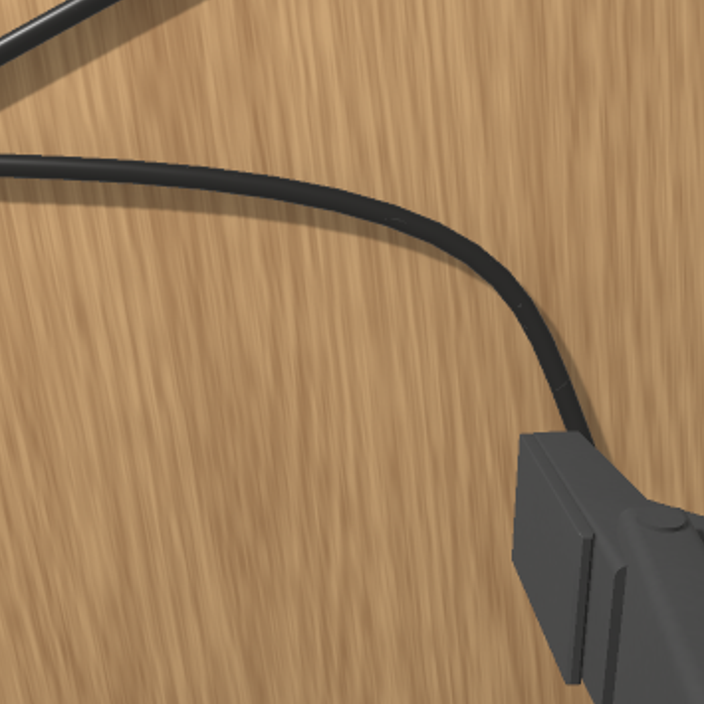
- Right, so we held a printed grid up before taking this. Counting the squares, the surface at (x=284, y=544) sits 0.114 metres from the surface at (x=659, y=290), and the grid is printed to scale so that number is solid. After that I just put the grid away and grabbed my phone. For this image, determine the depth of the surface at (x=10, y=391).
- 0.242 metres
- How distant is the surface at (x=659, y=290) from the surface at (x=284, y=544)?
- 0.114 metres
